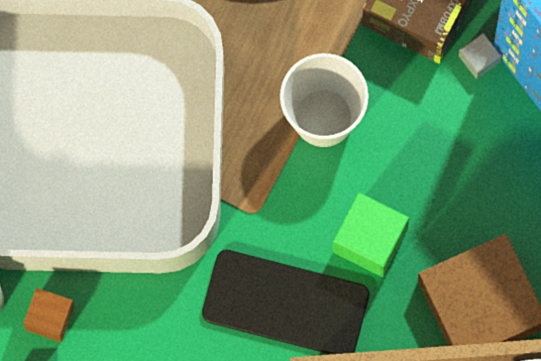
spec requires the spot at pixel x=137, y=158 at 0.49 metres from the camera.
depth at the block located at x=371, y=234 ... 4.21 metres
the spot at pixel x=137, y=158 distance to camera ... 4.28 metres
